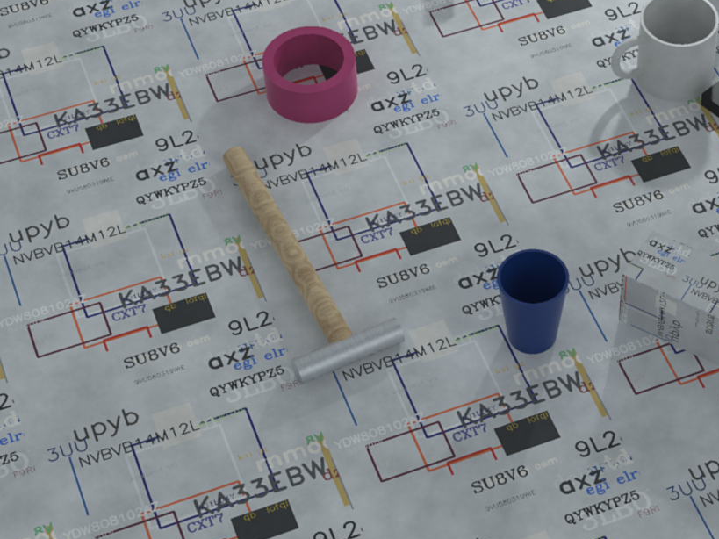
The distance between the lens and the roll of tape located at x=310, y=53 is 2.27 metres.
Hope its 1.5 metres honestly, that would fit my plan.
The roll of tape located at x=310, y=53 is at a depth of 2.27 metres.
